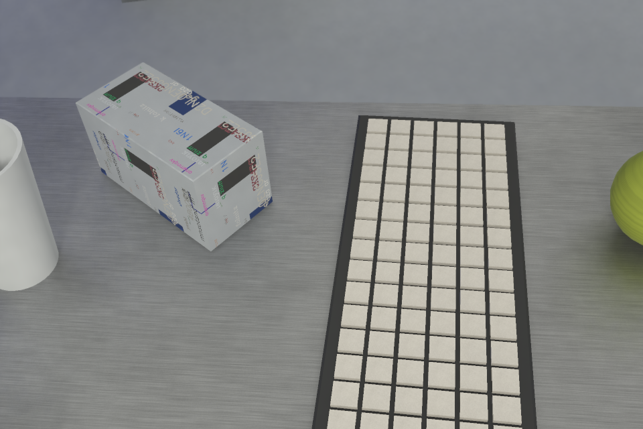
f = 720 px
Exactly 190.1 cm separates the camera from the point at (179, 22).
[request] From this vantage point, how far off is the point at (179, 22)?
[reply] 190.1 cm
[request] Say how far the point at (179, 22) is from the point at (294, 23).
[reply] 30.5 cm
